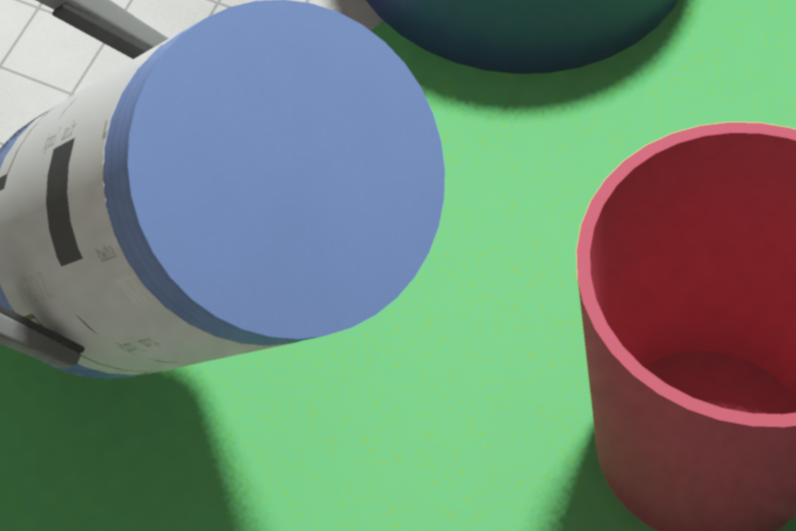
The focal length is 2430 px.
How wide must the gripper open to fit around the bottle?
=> about 6.6 cm
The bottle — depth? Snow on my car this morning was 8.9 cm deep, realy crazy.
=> about 46 cm
